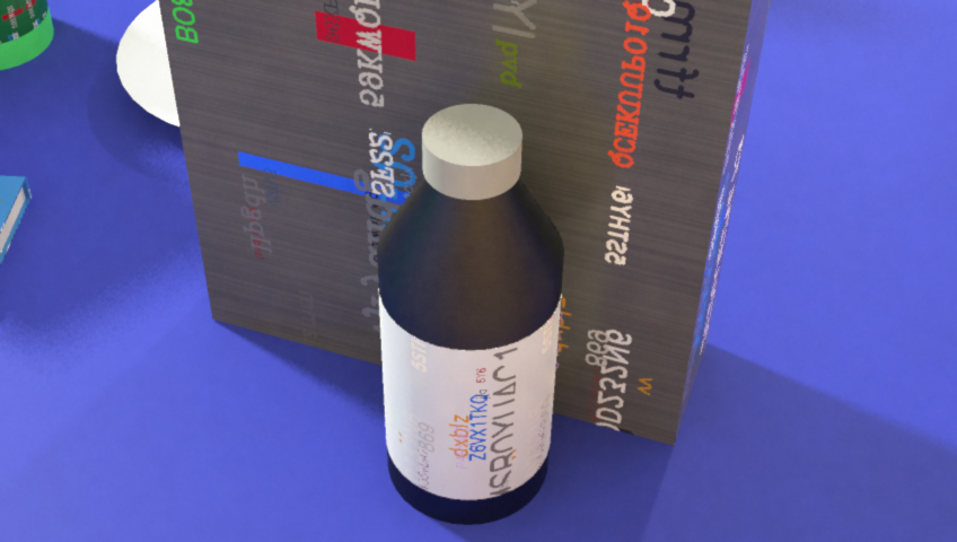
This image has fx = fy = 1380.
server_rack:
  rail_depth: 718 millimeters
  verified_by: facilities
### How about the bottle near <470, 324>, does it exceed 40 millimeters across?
Yes

